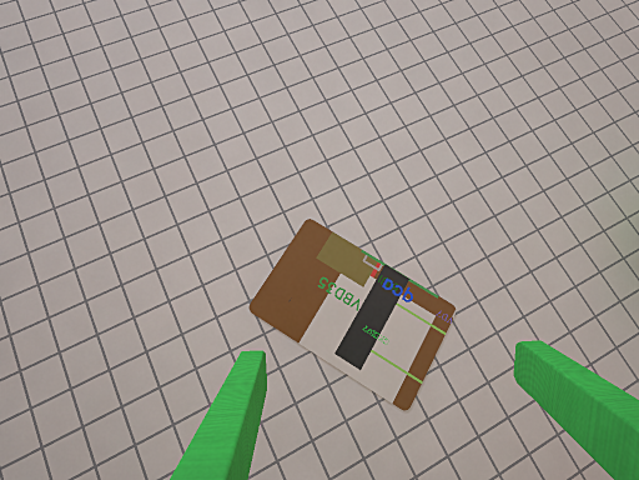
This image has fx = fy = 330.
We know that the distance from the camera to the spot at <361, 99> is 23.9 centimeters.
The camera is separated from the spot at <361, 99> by 23.9 centimeters.
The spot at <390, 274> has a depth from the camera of 20.7 centimeters.
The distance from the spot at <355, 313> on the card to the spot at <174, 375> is 10.9 centimeters.
